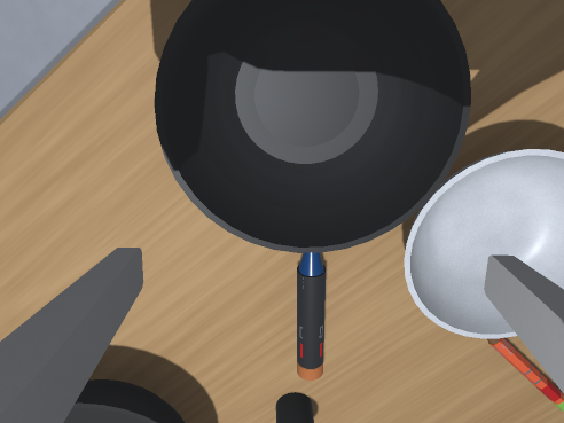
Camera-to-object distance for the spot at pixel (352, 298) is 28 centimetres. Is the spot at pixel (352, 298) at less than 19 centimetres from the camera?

no

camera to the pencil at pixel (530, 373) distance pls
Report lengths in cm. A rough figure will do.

30 centimetres

